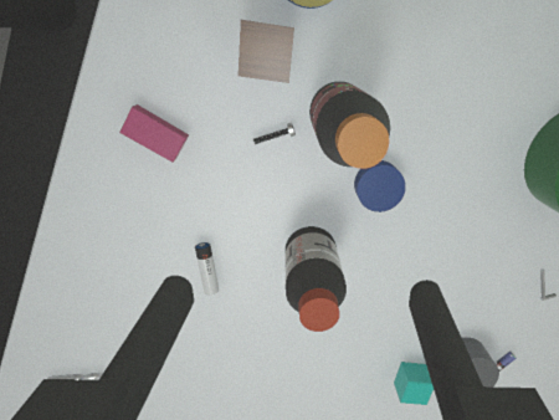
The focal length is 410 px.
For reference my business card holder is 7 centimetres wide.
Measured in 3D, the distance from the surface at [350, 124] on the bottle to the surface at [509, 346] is 37 centimetres.
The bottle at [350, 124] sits 23 centimetres from the camera.
